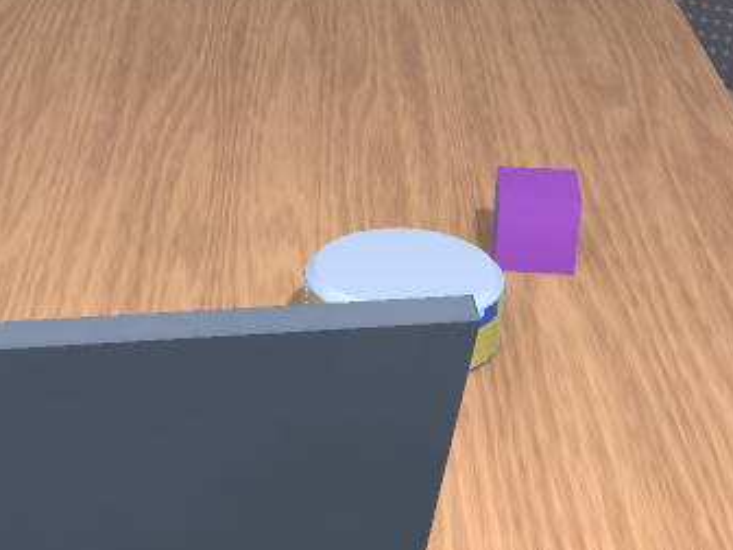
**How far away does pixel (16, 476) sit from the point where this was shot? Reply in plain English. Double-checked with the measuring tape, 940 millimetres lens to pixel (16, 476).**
That's given as 940 millimetres.

